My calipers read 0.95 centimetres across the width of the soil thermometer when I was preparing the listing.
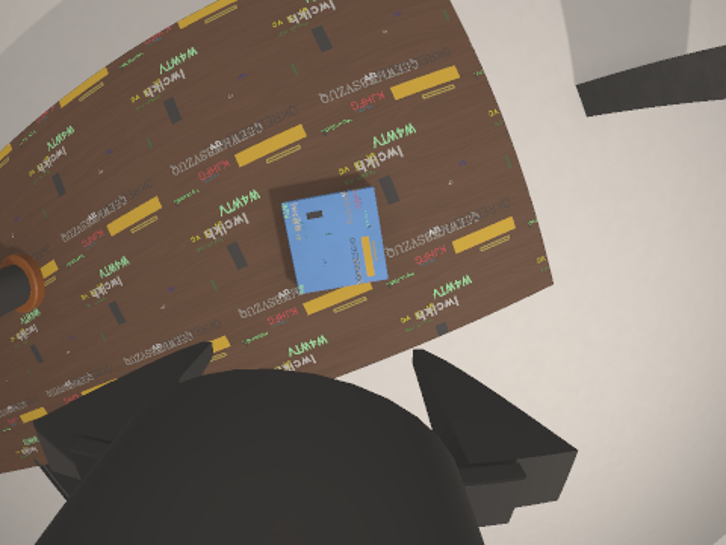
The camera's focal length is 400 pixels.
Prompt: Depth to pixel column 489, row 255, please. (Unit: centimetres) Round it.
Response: Roughly 49 centimetres from the viewpoint.

